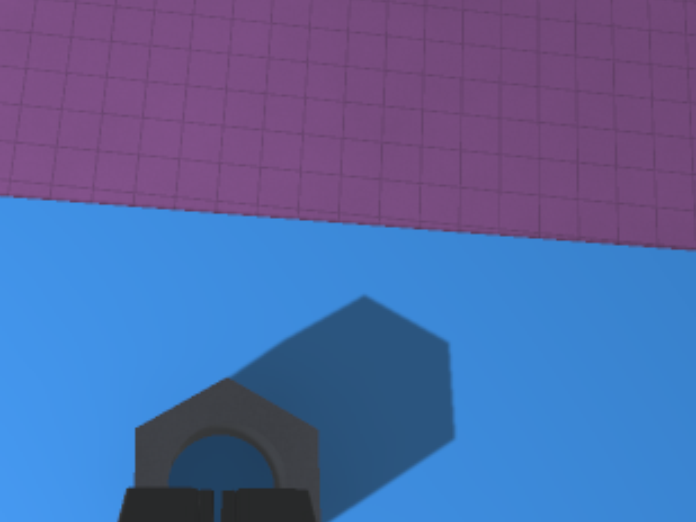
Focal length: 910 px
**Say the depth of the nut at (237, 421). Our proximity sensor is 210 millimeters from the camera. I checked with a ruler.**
The nut at (237, 421) sits about 157 millimeters away.

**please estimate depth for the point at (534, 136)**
It's roughly 207 millimeters from the lens.

